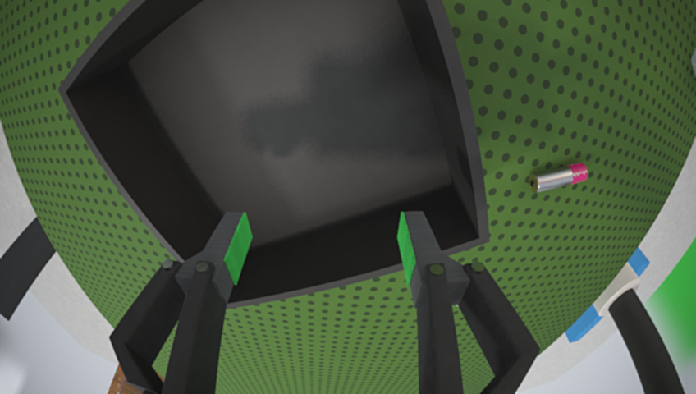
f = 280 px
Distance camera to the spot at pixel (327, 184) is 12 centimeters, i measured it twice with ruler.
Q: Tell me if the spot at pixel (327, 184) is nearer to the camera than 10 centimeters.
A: nope
